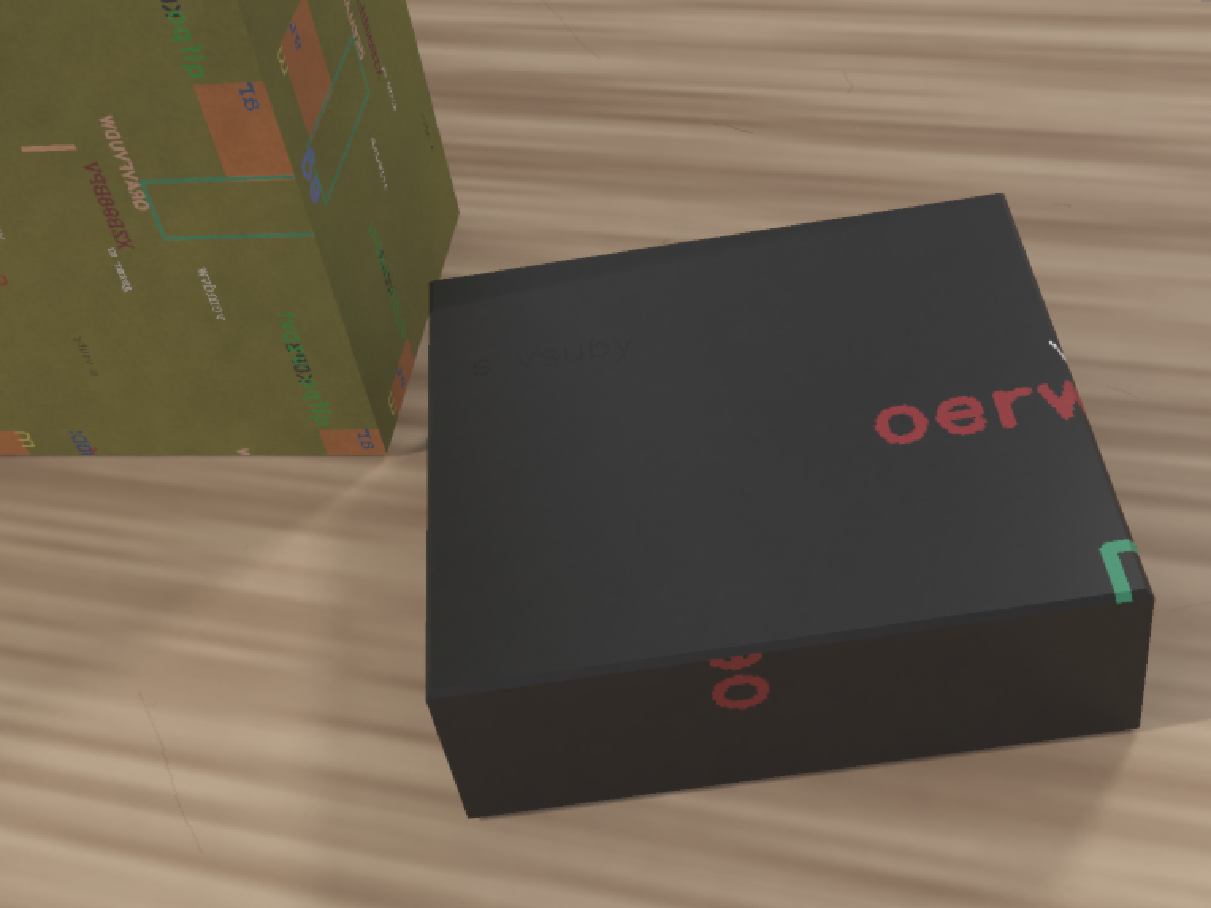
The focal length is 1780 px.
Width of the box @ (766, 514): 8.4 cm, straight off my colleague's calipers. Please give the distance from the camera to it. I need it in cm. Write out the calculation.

Actual size ≈ 8.4 cm (from the question)
Opposite edges: (427, 547), (1101, 456)
Apparent size = √((1101 − 427)² + (547 − 456)²) = 680 px
Depth = focal length × actual size ÷ apparent size = 1780 × 8.4 ÷ 680 = 22.0 cm
